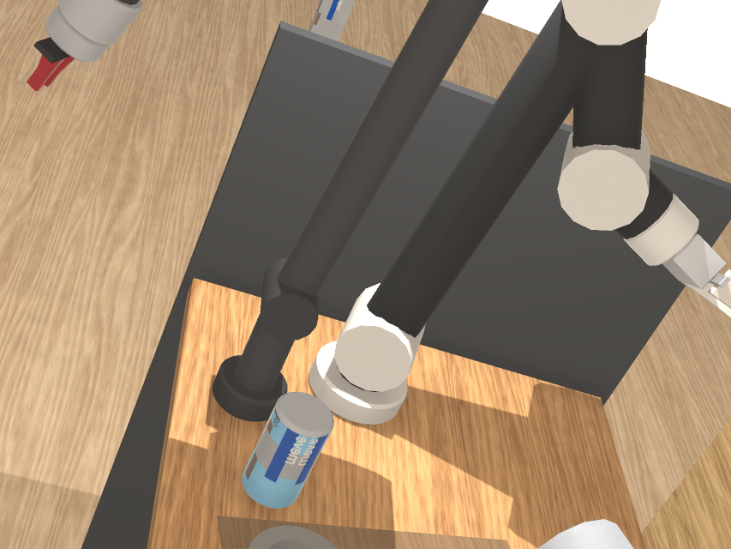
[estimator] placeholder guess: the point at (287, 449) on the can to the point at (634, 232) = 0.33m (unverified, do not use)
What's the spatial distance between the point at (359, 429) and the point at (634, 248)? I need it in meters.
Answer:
0.41 m
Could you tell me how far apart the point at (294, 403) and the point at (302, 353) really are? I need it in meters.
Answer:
0.28 m
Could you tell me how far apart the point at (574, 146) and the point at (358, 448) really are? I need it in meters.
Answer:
0.45 m
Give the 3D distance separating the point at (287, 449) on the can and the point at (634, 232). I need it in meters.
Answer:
0.44 m
